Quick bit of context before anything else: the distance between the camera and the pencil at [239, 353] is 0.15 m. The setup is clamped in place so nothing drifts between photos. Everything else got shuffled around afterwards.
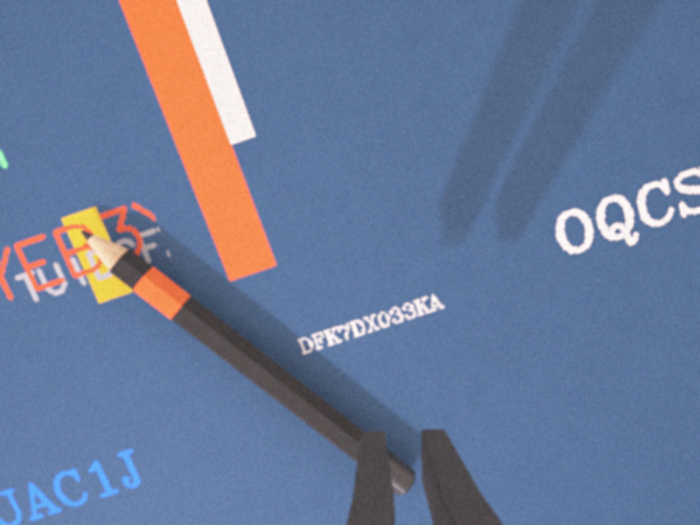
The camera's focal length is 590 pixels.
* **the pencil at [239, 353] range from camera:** 0.15 m.
